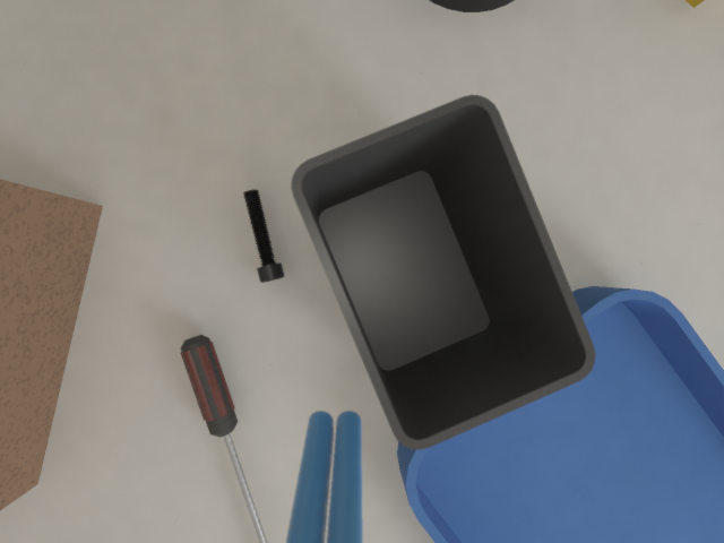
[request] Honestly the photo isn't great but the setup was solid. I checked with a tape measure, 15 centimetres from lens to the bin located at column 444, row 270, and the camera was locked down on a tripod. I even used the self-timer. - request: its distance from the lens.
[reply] 15 centimetres
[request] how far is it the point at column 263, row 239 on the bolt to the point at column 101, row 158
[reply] 6.8 centimetres
